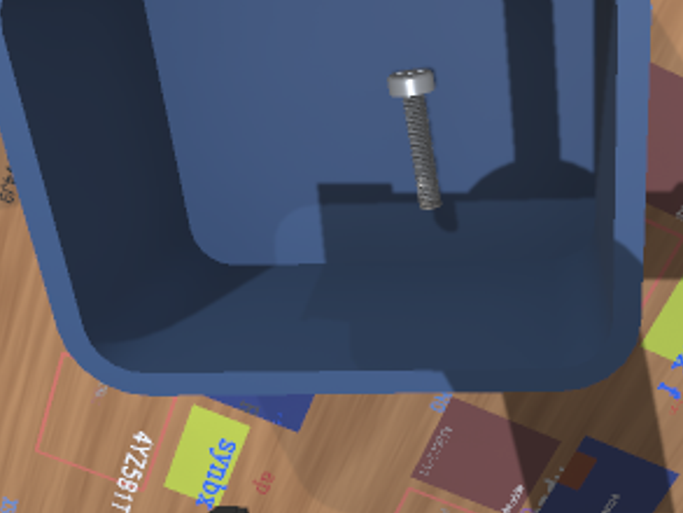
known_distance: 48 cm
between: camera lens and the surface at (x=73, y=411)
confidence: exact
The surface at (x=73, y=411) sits 48 cm from the camera.
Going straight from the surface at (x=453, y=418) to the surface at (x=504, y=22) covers 20.9 cm.
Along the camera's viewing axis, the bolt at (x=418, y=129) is 35.3 cm out.
